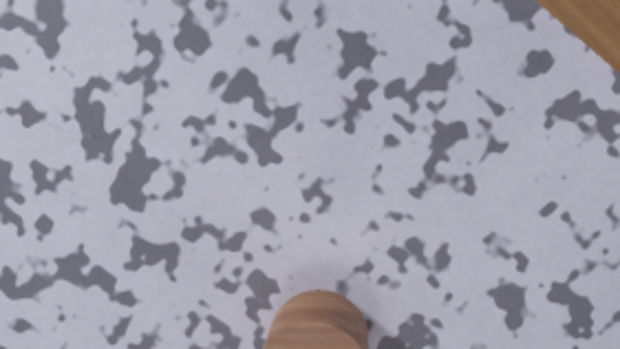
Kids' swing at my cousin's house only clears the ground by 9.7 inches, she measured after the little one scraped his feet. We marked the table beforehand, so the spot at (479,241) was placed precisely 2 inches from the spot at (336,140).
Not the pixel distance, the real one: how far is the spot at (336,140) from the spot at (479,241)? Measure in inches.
2
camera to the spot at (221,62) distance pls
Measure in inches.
8.4
